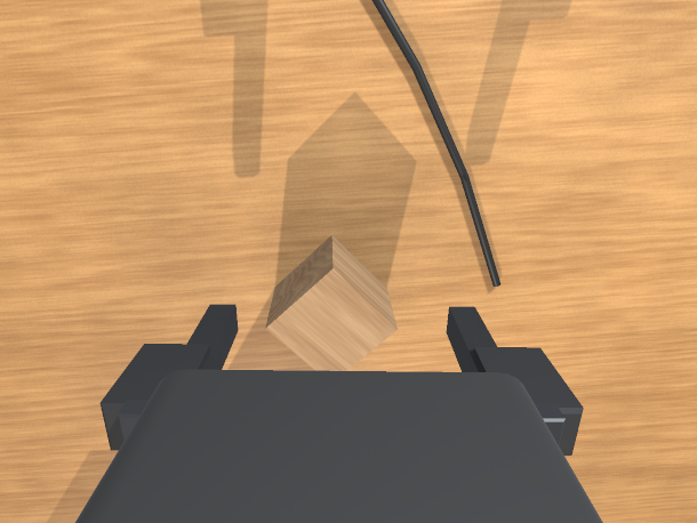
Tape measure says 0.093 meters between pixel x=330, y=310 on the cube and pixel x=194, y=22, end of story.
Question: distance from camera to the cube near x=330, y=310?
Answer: The distance between the lens and the cube near x=330, y=310 is 0.14 meters.

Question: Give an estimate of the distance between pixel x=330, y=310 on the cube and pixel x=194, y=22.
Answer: The vector from pixel x=330, y=310 on the cube to pixel x=194, y=22 has a length of 0.093 meters.

